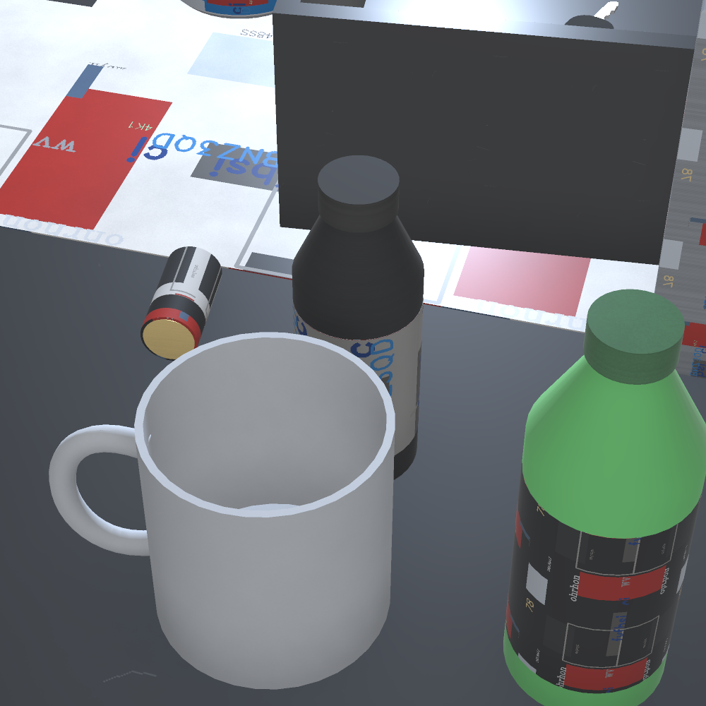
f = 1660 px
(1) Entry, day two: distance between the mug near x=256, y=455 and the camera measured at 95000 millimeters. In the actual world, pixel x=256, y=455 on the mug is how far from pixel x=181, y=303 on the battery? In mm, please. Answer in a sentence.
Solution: They're about 107 millimeters apart.
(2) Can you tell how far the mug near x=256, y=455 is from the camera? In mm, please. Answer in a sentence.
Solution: 95000 millimeters can't be right. It looks like about 656 millimeters.
